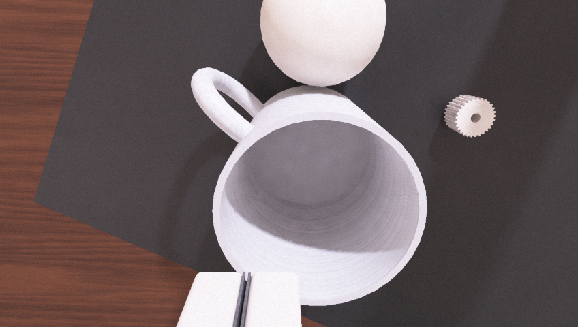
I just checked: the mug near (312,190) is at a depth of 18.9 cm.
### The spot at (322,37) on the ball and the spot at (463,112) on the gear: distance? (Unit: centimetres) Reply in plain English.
The spot at (322,37) on the ball and the spot at (463,112) on the gear are 8.7 cm apart.

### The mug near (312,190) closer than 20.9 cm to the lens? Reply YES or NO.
YES

